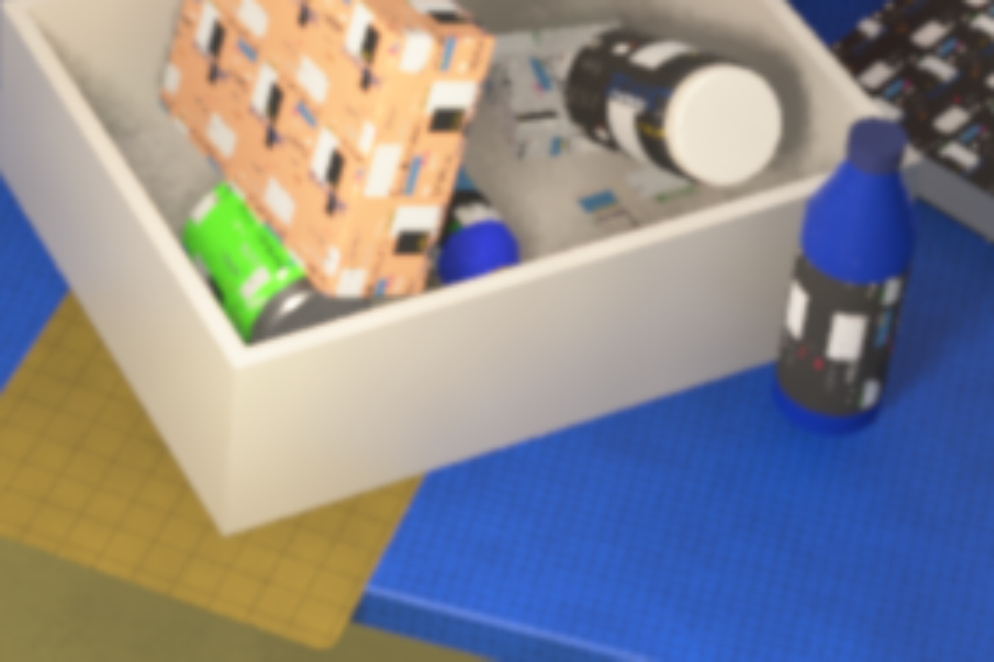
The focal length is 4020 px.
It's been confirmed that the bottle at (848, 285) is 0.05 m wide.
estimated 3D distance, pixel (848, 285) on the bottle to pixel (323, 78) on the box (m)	0.26
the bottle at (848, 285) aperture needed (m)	0.05
